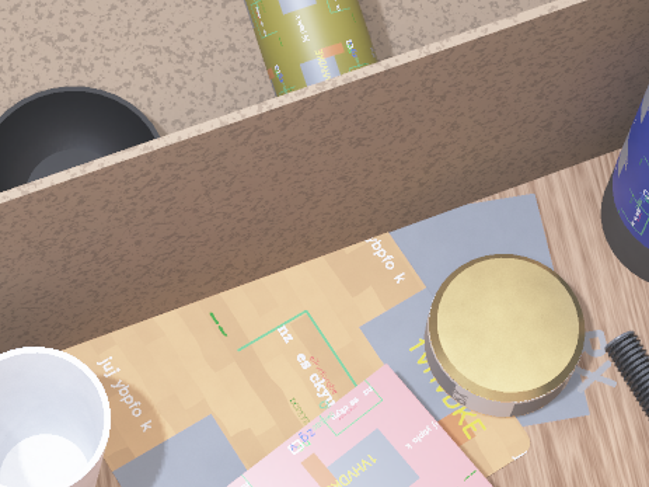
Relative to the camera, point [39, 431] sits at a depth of 1213mm.
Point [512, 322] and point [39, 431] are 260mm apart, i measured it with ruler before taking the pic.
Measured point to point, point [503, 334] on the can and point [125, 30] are 289mm apart.
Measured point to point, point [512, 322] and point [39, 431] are 260mm apart.
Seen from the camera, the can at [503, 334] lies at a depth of 1218mm.
